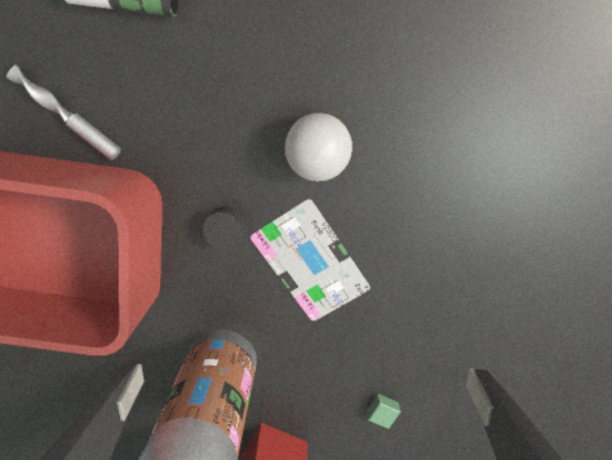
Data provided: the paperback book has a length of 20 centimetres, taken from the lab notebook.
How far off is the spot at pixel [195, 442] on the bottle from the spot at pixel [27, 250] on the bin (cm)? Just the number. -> 20.2
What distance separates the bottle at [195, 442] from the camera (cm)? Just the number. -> 25
